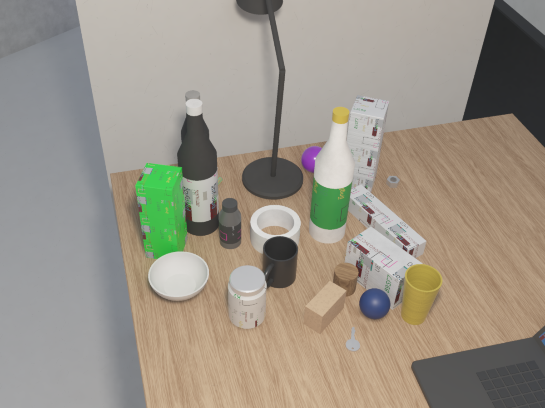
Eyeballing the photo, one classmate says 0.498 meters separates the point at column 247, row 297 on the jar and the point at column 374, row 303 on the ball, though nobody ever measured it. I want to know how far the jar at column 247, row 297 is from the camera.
Roughly 1.129 meters
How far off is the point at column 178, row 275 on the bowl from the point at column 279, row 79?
Roughly 0.424 meters
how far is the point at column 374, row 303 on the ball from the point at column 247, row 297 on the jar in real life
Roughly 0.232 meters
